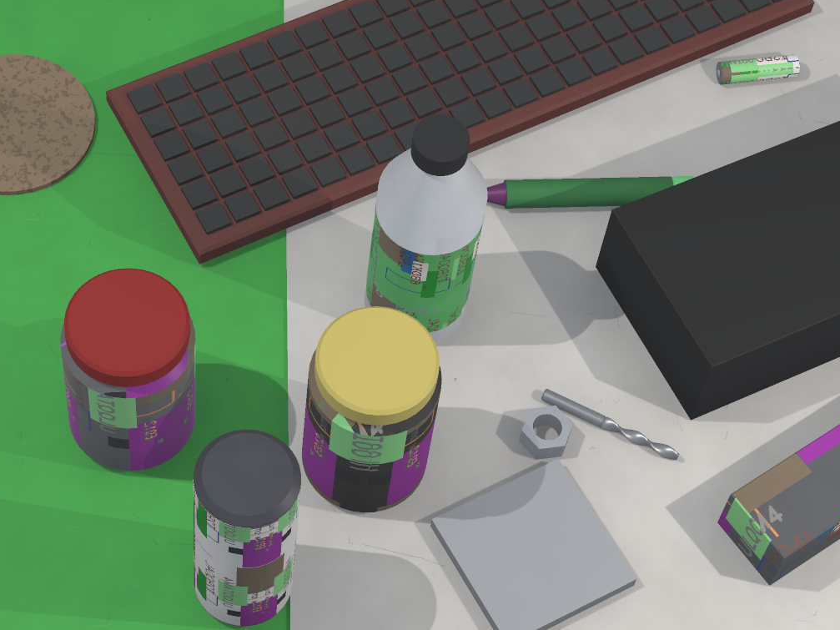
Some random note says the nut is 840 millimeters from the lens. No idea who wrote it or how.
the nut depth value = 1266 millimeters
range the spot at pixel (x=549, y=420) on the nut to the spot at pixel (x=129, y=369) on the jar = 256 millimeters
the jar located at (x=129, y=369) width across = 69 millimeters
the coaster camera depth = 1356 millimeters
